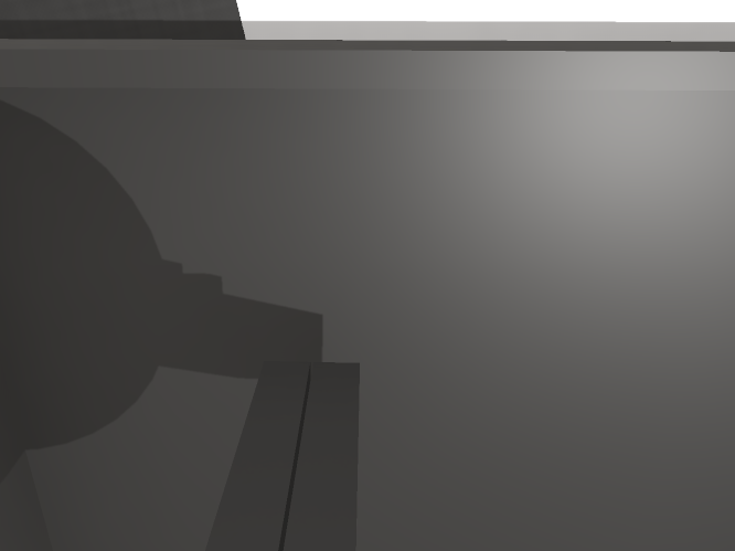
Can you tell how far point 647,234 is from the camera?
135 millimetres
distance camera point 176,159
128 millimetres
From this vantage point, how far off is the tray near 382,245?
136 millimetres
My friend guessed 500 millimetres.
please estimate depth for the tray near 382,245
136 millimetres
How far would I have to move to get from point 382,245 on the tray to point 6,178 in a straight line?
82 millimetres
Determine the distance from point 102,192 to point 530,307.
99 millimetres
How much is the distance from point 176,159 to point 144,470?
86 millimetres
